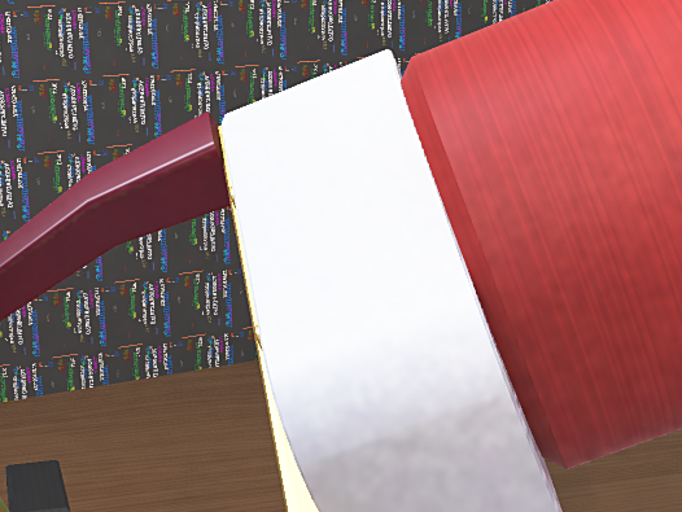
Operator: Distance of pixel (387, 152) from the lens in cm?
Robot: 22.9
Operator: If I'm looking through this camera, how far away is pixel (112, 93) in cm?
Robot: 336
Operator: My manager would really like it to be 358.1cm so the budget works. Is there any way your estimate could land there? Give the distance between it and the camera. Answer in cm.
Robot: 336
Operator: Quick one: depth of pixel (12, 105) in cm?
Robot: 326.1
